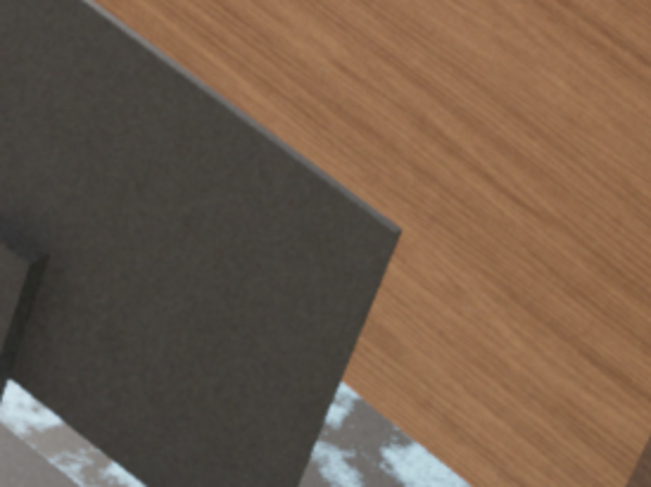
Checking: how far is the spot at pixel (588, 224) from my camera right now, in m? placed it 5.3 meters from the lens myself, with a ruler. 5.3
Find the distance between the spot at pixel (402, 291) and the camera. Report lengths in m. 5.06
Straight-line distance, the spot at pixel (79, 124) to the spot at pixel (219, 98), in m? 0.15
